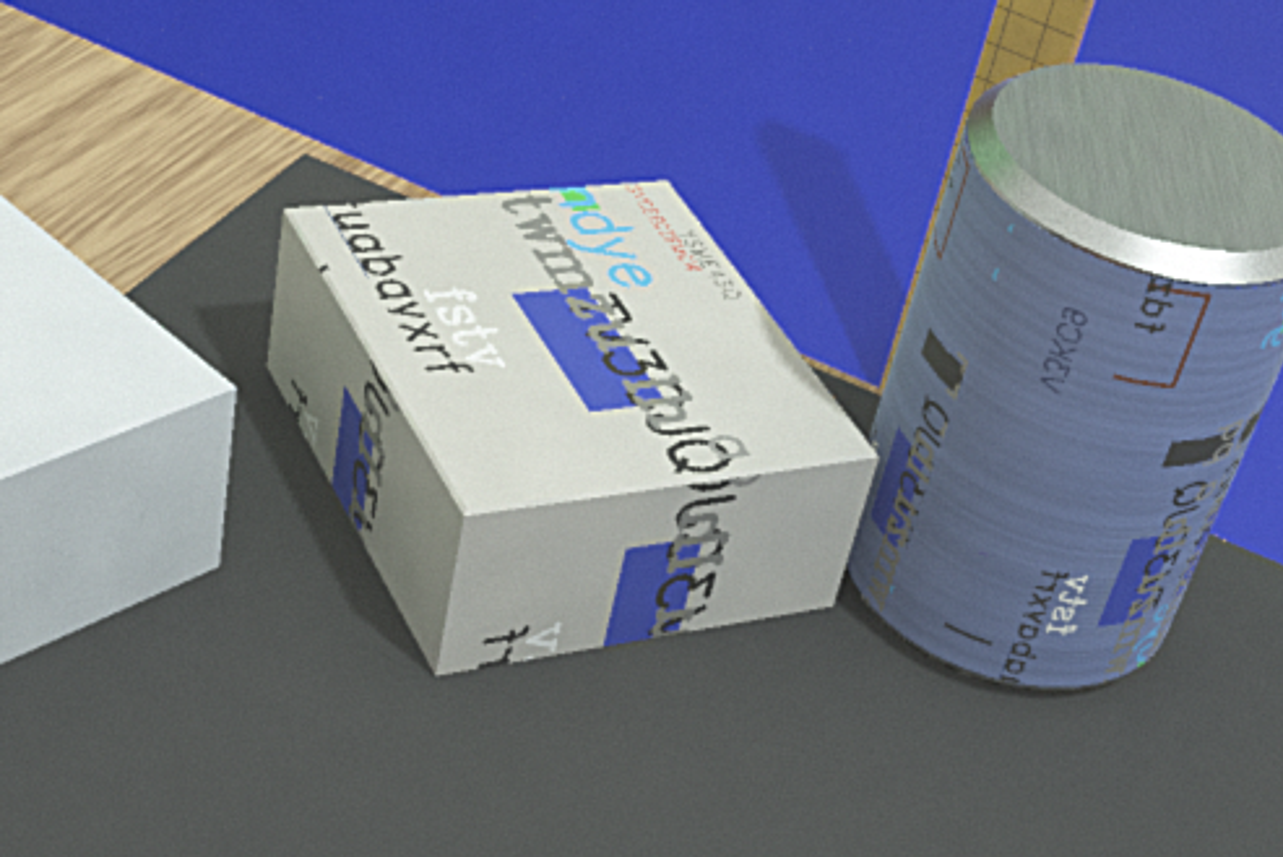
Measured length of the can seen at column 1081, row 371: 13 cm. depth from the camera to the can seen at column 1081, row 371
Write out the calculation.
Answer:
Real span = 13.0 cm (given)
Edges: (984, 680), (1182, 85)
Apparent span = √((1182 − 984)² + (680 − 85)²) = 627 px
Focal length ≈ 2450 px
Depth = focal length × real span ÷ apparent span = 2450 × 13.0 ÷ 627 = 50.8 cm
